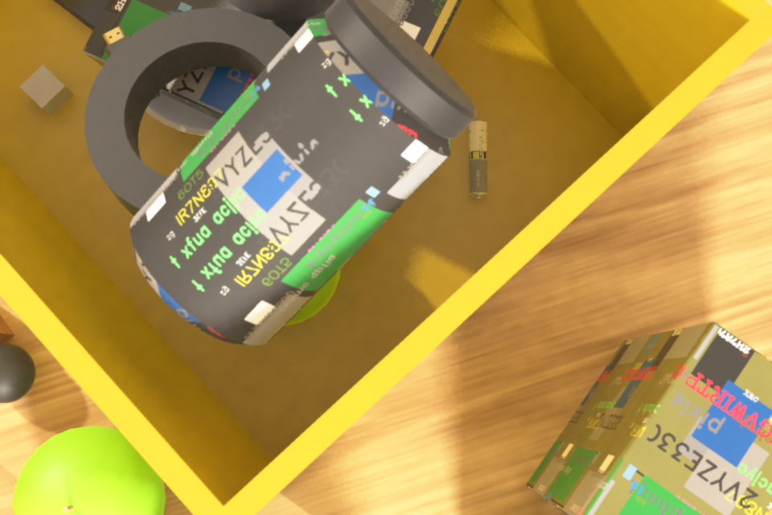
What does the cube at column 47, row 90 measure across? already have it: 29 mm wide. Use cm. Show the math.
Actual size ≈ 2.9 cm (given)
So the width is 2.9 cm.
